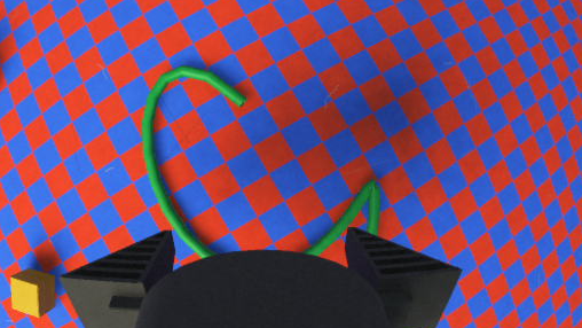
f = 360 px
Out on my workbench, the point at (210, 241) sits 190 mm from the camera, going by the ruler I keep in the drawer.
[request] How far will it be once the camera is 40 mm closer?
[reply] 150 mm
